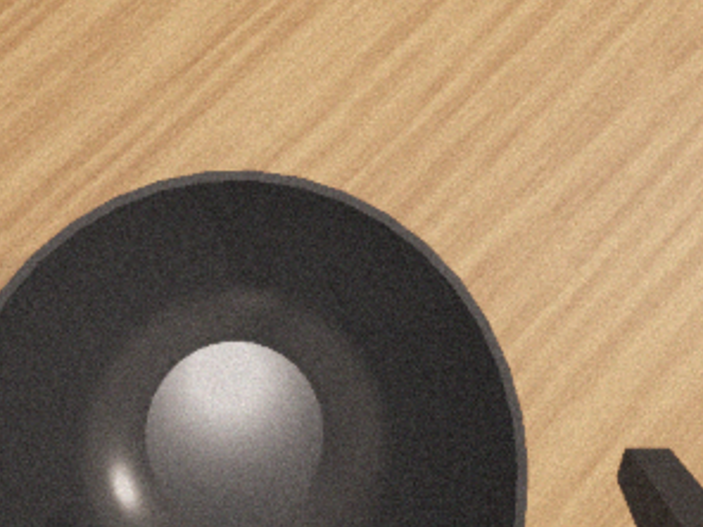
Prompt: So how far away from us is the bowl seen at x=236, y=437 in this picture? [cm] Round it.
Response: 25 centimeters

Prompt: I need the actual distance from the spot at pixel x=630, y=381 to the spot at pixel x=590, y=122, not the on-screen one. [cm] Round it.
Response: 10 centimeters

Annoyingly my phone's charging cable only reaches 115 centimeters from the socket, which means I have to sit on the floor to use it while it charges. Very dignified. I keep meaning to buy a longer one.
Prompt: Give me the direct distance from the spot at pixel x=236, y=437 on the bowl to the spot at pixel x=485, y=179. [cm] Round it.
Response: 13 centimeters

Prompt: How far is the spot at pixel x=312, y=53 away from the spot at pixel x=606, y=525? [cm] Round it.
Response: 20 centimeters

